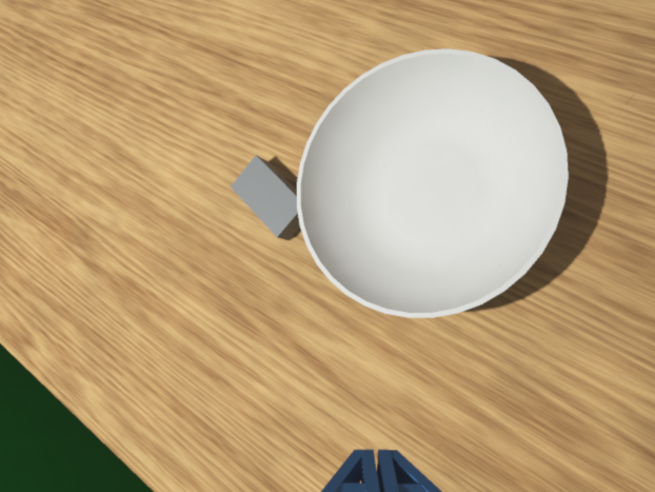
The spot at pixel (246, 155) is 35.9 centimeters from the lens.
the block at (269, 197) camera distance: 32.9 centimeters
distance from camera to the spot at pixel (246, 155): 35.9 centimeters
